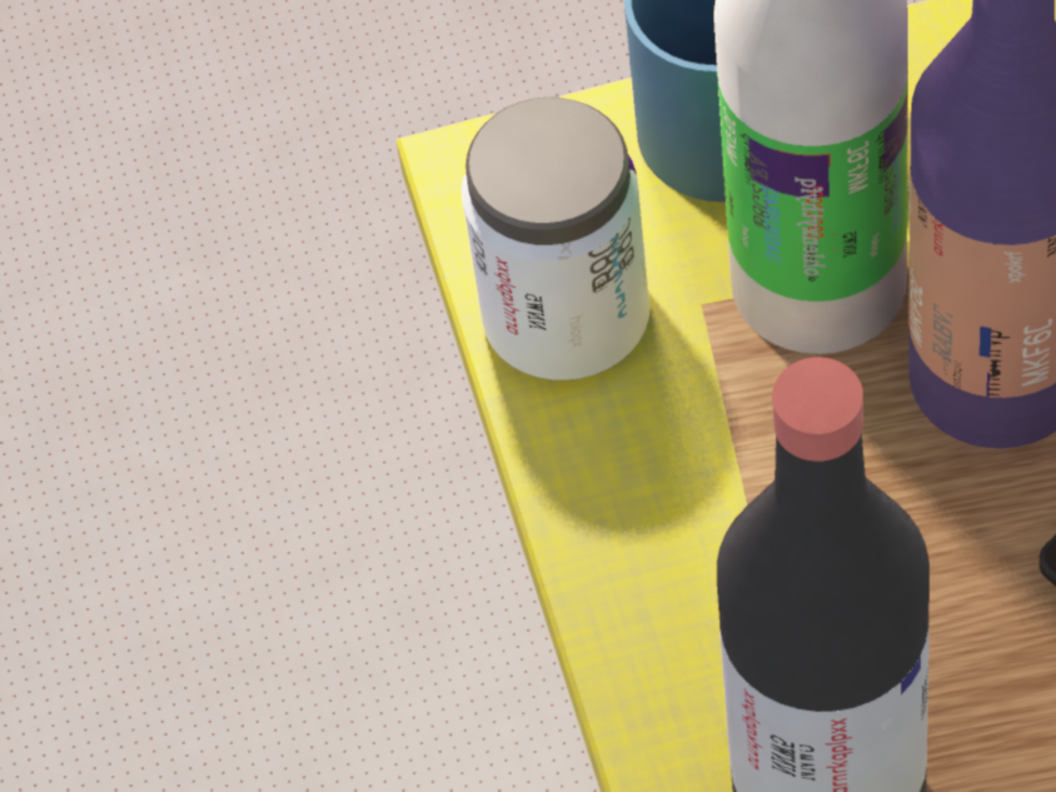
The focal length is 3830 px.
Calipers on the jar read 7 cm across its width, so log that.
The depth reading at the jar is 153 cm.
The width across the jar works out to 7 cm.
